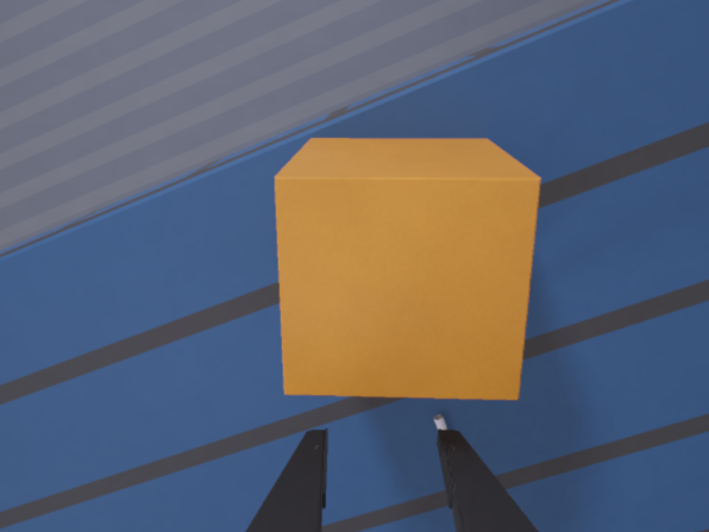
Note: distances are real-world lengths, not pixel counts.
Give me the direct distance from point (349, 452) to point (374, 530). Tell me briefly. About 3.3 centimetres, straight-line.
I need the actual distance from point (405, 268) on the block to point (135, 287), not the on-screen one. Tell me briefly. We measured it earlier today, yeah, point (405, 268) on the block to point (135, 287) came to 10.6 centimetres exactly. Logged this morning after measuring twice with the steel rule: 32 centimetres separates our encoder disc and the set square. Straight line: 10.6 centimetres.
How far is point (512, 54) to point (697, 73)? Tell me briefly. It comes to 4.9 centimetres.
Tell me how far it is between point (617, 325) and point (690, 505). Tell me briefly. It comes to 7.4 centimetres.
